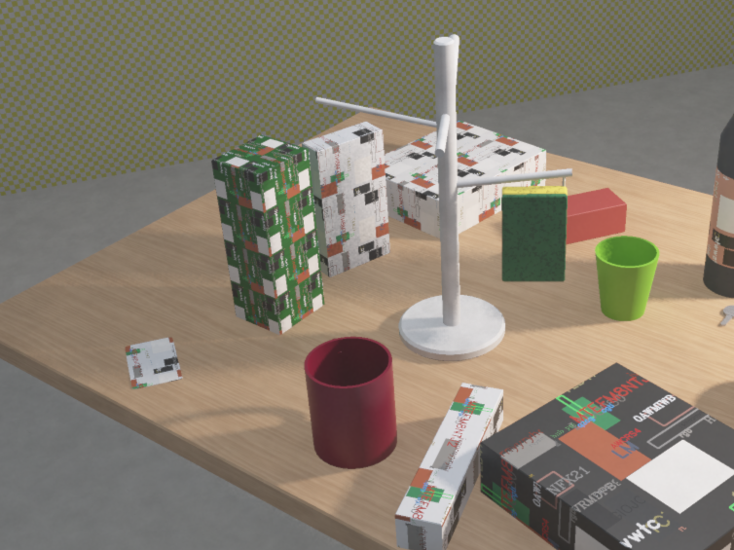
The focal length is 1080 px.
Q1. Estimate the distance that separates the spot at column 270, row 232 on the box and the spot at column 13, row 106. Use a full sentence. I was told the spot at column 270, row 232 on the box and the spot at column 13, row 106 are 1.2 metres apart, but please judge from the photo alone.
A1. Taking depth into account, the spot at column 270, row 232 on the box and the spot at column 13, row 106 are 2.461 metres apart.

